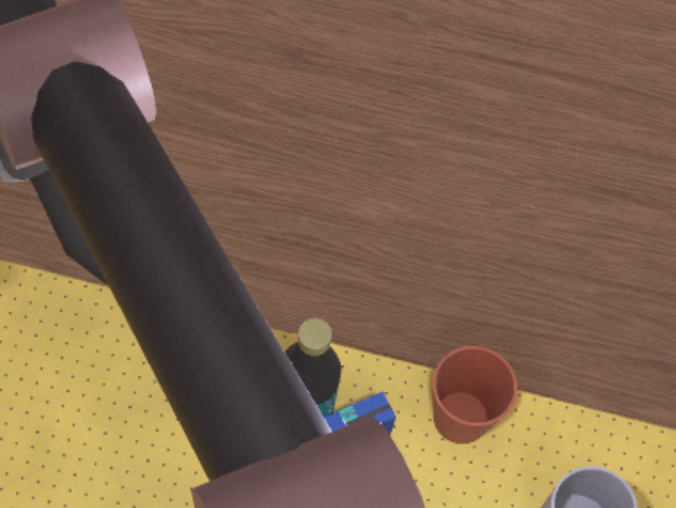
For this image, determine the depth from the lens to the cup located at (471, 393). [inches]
66.1in

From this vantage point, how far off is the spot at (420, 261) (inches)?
103.2in

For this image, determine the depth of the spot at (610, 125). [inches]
108.1in

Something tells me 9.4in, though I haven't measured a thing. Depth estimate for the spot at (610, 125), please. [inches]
108.1in

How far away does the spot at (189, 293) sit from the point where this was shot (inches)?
38.2in

